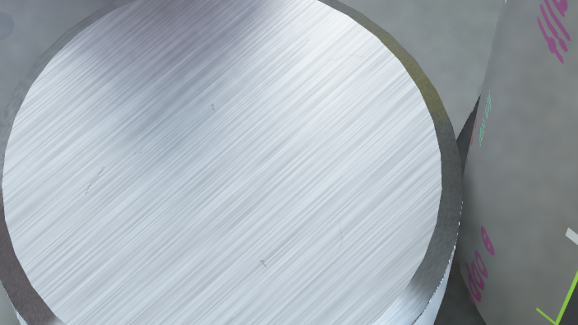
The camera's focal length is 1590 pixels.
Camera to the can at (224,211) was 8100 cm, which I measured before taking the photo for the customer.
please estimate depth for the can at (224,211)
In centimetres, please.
It looks closer to 27.5 cm, so I'd double-check that 8100 cm.
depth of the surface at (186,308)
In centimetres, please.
Around 26.8 cm.
